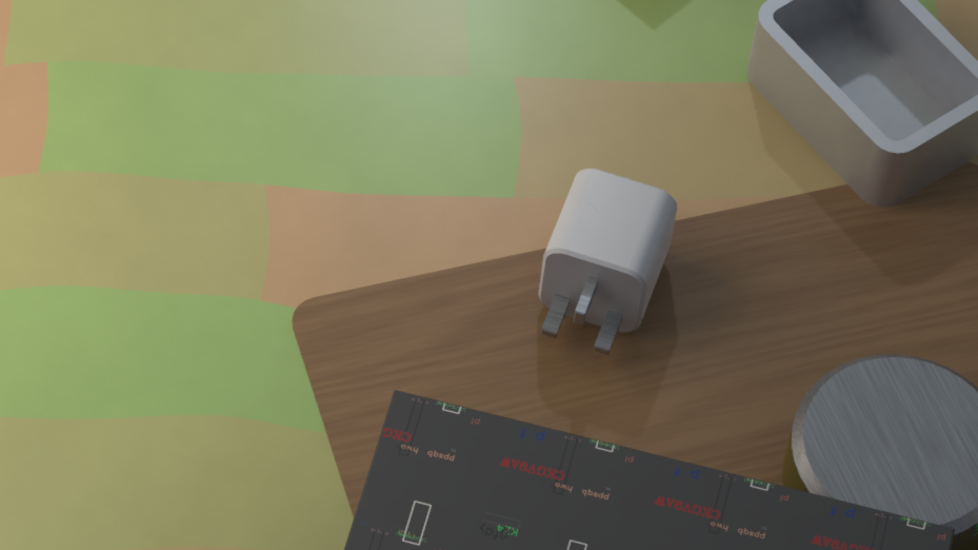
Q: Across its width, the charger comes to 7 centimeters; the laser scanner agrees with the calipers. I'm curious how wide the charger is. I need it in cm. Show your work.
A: True size ≈ 7.0 cm, as given
No estimate is needed, so the answer is 7.0 cm.
